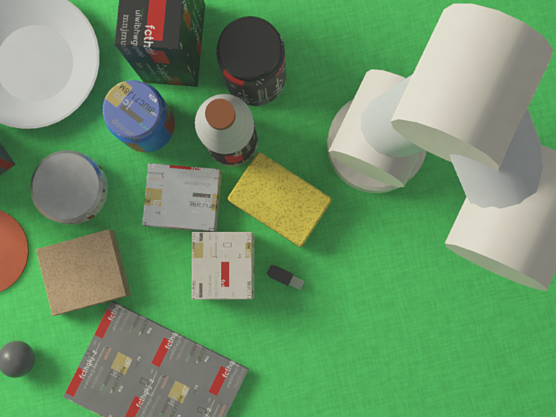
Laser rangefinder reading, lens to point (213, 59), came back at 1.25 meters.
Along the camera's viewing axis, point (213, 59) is 1.25 meters out.
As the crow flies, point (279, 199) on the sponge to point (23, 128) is 0.391 meters.
